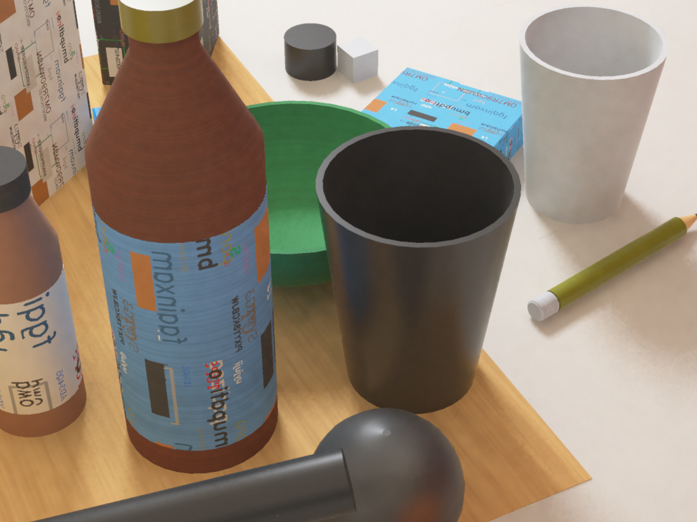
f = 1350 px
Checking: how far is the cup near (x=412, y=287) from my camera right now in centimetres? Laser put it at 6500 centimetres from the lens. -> It looks closer to 56.3 centimetres, so I'd double-check that 6500 centimetres.
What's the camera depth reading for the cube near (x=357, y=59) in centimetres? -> roughly 83.8 centimetres
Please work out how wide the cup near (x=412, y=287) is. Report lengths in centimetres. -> roughly 7.7 centimetres
